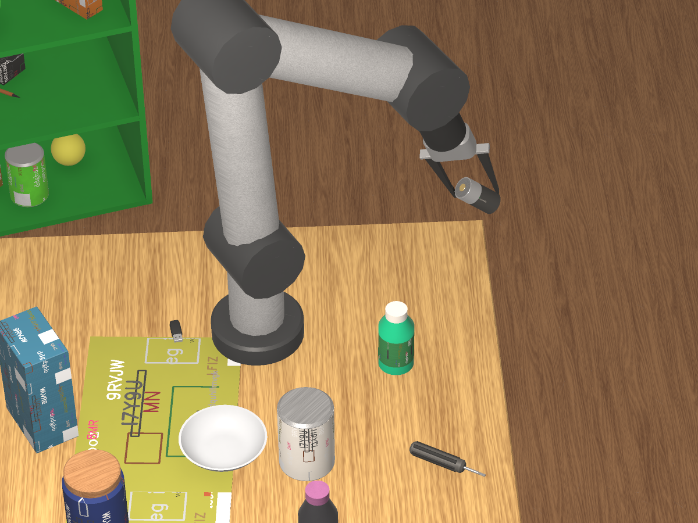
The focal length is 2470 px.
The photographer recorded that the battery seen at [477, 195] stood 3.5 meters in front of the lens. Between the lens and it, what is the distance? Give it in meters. 3.5 meters.
